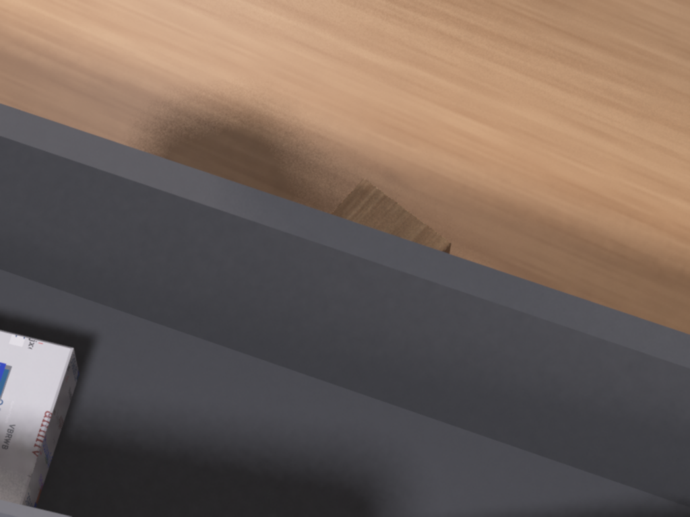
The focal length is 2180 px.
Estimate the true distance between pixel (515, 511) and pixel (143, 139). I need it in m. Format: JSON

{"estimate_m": 0.209}

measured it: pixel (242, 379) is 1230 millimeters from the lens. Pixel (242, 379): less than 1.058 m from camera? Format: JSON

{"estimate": false}

